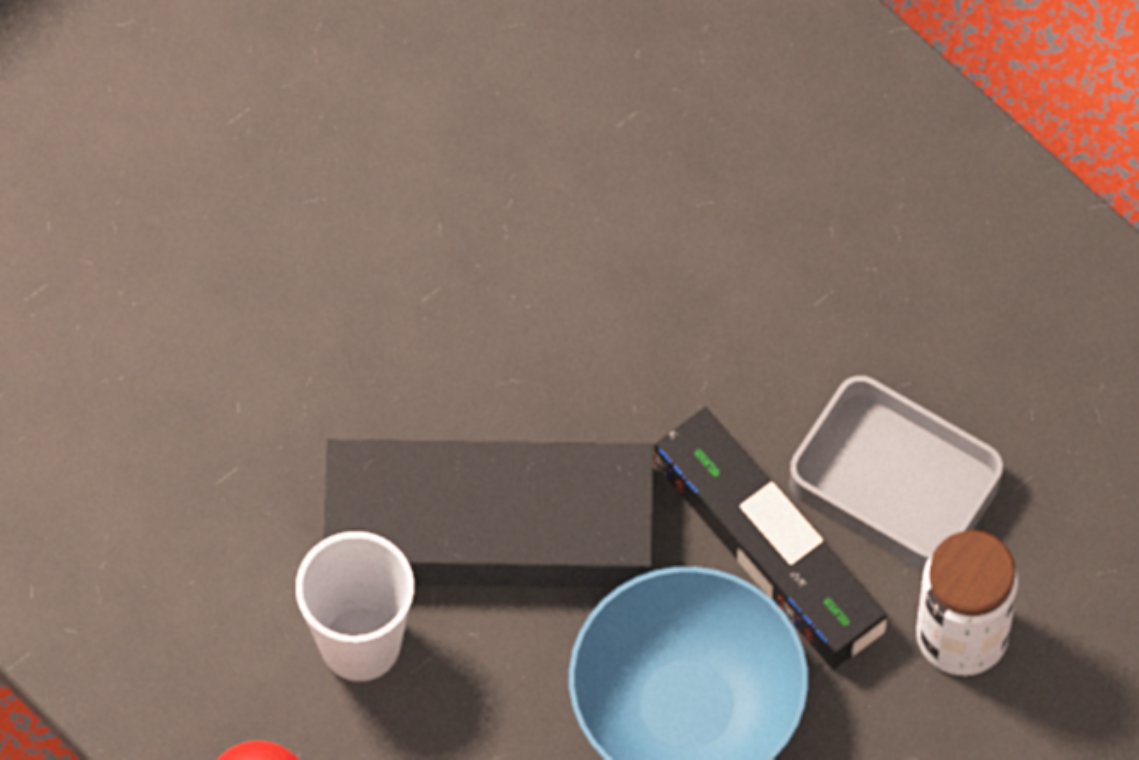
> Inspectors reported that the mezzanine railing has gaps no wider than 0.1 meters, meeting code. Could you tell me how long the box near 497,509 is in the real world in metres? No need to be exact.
The span of the box near 497,509 along its longest direction is 0.2 meters.
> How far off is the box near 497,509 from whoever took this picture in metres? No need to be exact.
The range from the camera to the box near 497,509 is 4.3 meters.
